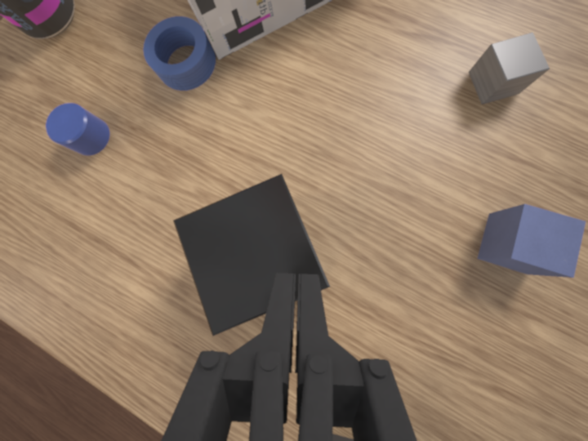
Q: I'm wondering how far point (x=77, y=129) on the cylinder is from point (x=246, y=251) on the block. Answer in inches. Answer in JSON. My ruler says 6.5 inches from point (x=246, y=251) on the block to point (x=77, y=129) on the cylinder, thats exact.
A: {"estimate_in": 6.5}
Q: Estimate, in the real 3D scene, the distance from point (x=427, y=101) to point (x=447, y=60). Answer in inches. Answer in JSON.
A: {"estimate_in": 1.5}
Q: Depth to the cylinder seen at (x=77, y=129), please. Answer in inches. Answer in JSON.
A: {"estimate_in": 7.6}
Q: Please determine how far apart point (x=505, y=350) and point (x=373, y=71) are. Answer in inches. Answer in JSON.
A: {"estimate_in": 8.4}
